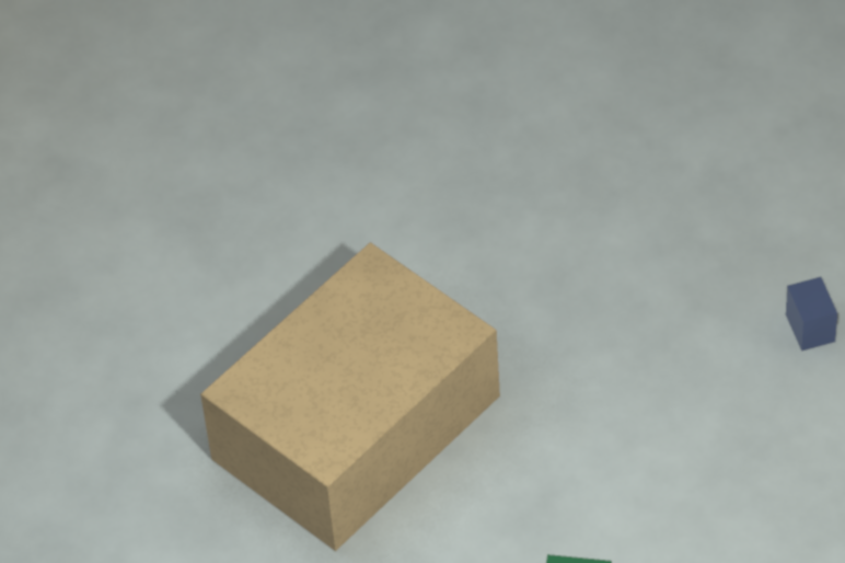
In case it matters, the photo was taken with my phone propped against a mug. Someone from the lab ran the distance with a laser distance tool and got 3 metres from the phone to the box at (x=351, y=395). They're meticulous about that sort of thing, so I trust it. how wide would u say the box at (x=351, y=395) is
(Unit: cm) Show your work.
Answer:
Depth = 300.0 cm (as stated)
Edge pixels: (251, 488), (452, 299)
Span in the image = √((452 − 251)² + (488 − 299)²) = 276 px
Focal length ≈ 3700 px
Actual span = depth × span in the image / focal length = 300.0 × 276 / 3700 = 22.4 cm
